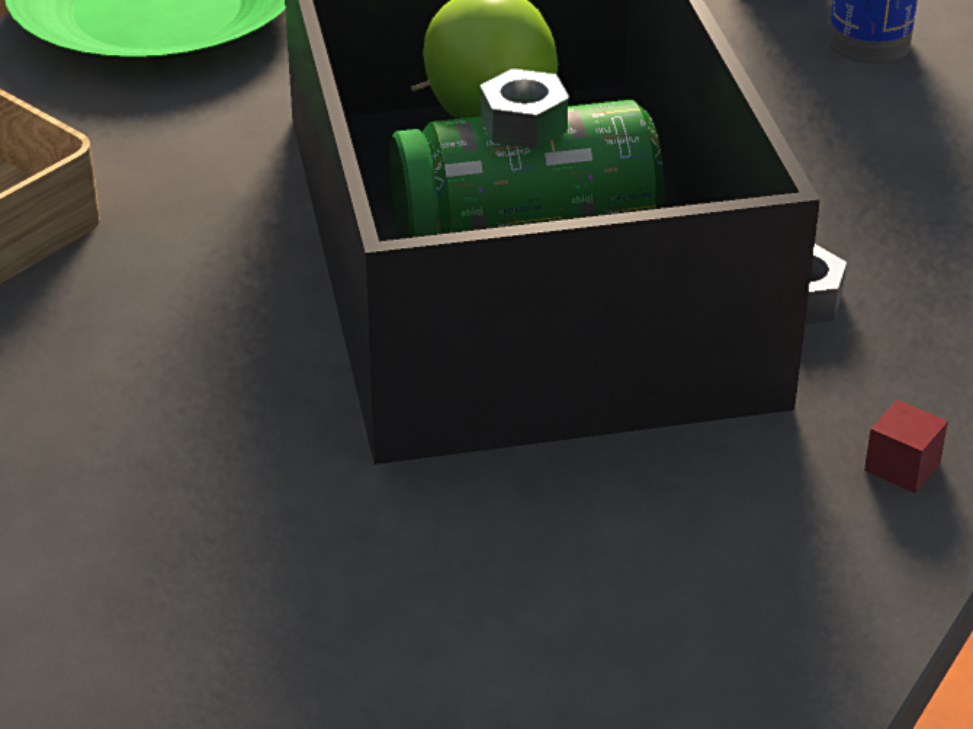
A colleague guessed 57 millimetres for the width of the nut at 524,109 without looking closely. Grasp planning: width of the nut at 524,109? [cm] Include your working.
Depth ≈ 102.2 cm
Endpoints: (481, 109), (567, 109)
Size in pixels = 567 − 481 = 86 px
Focal length ≈ 2070 px
Real size = depth × size in pixels ÷ focal length = 102.2 × 86 ÷ 2070 = 4.2 cm
